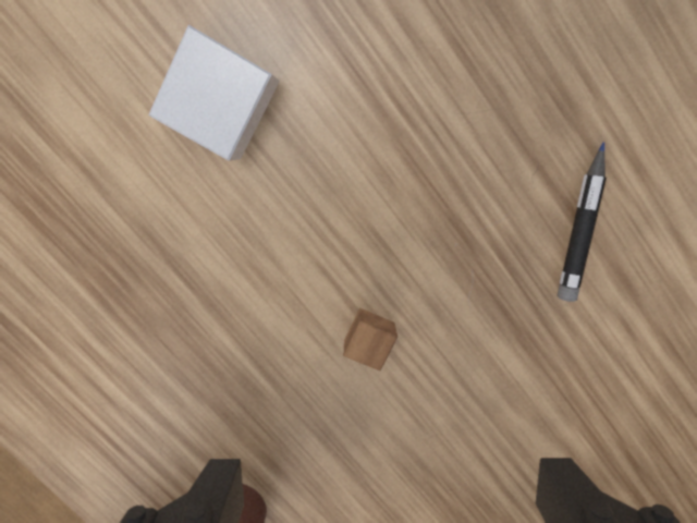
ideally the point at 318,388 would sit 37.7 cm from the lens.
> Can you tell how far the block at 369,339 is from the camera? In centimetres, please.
25.1
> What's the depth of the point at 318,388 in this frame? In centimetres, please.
28.3
